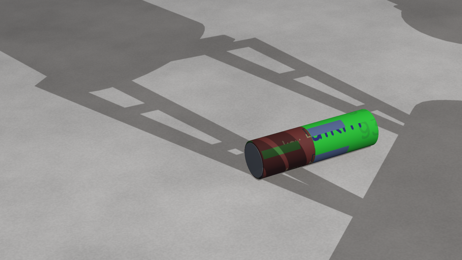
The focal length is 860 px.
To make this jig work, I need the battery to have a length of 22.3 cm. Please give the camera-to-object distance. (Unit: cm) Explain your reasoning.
Actual size ≈ 5.2 cm
Opposite edges: (246, 162), (376, 123)
Size in the image = √((376 - 246)² + (162 - 123)²) = 136 px
Distance = focal length · actual size / size in the image = 860 · 5.2 / 136 = 32.9 cm
